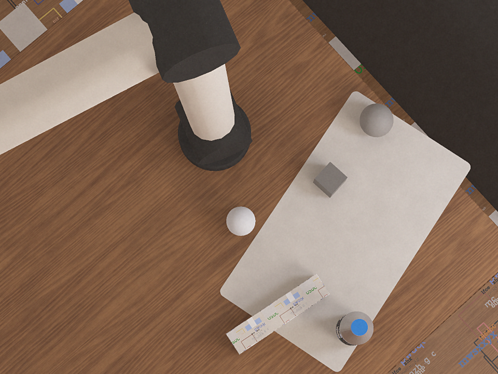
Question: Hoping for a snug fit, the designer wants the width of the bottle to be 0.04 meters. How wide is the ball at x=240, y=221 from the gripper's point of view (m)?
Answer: The physical width of the ball at x=240, y=221 comes out to 0.05 m.

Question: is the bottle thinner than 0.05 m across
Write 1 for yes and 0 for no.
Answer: 0

